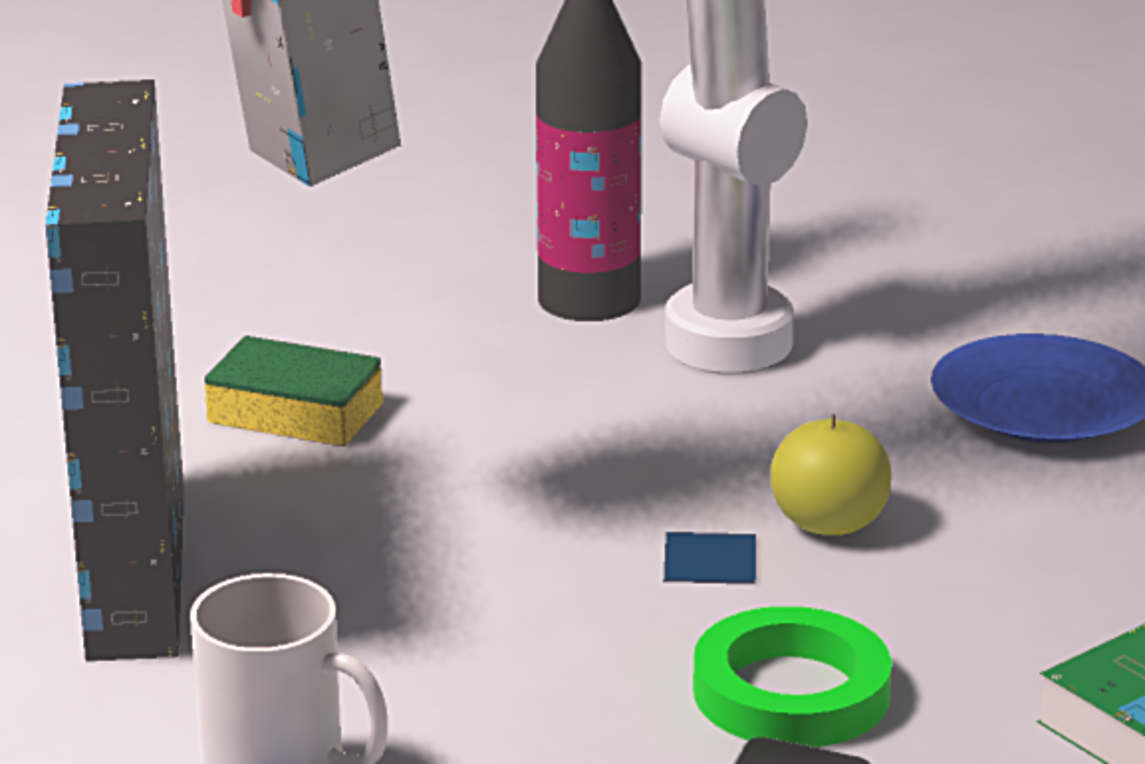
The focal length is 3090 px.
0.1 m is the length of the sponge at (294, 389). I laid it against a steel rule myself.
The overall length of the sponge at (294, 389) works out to 0.1 m.
